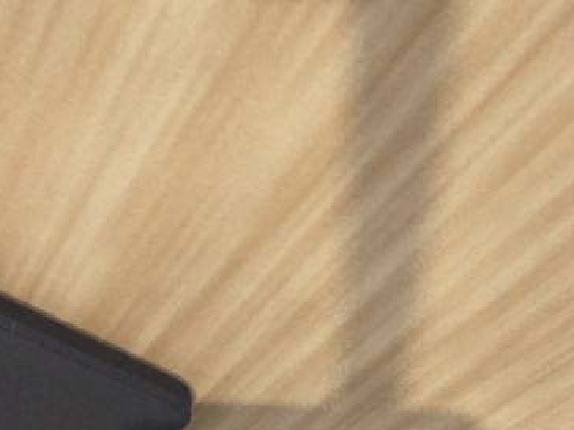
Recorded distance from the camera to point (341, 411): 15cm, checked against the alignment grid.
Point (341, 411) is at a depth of 15cm.
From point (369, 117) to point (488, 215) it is 3.3cm.
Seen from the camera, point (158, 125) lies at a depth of 10.4cm.
